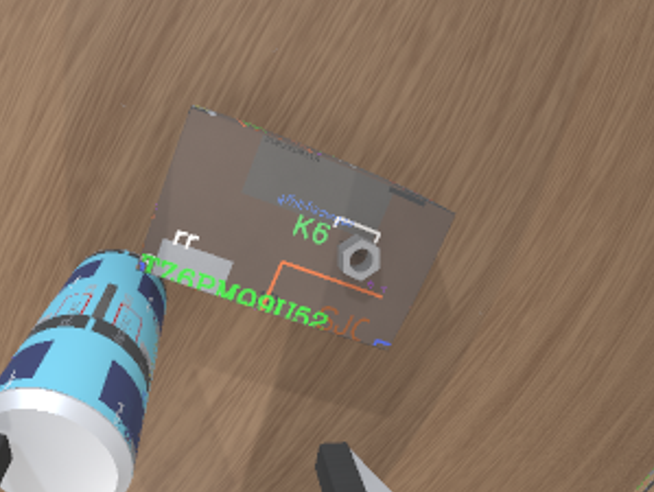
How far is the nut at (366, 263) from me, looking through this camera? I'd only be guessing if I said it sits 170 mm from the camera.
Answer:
209 mm
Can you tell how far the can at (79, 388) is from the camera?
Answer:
119 mm
